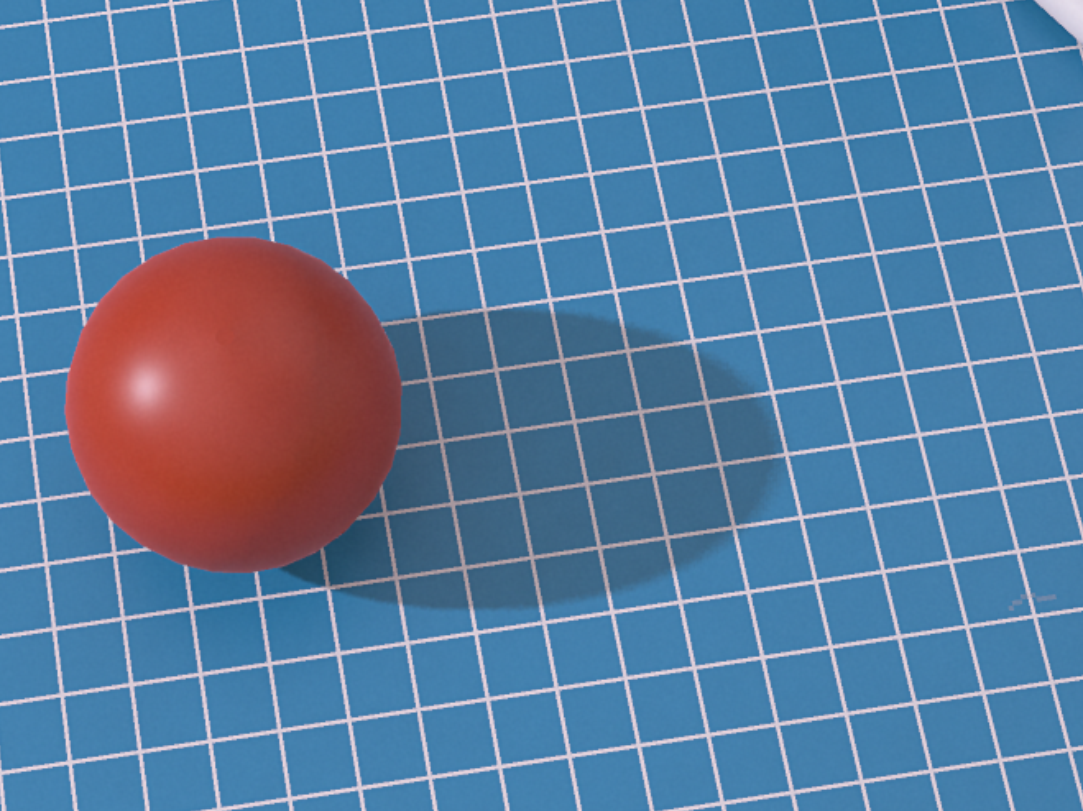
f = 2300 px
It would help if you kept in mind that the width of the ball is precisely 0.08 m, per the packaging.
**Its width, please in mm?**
80 mm

